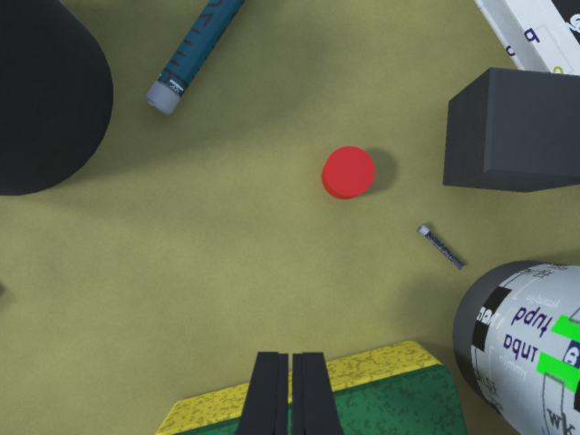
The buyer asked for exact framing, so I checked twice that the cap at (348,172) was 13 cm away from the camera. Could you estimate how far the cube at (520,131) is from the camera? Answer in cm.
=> Approx. 11.1 cm.
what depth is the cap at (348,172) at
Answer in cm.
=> 13 cm.
